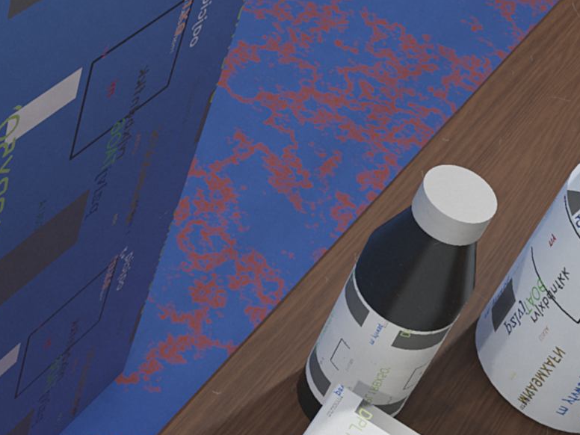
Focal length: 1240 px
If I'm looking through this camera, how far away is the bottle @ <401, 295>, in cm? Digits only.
48.5
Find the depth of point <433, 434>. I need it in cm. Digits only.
57.1
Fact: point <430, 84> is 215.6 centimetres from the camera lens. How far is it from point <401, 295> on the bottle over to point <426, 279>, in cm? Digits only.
1.2
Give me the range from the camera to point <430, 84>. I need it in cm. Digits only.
215.6
